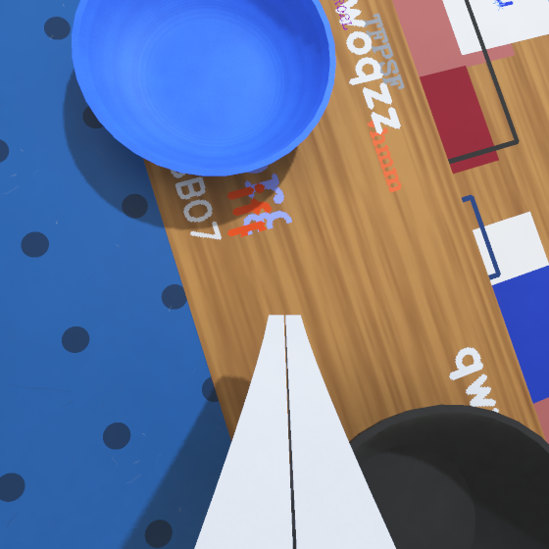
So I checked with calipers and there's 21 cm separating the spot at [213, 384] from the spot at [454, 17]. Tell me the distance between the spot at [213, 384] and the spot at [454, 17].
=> 21 cm.
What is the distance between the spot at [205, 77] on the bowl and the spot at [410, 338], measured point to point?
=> 14.6 cm.
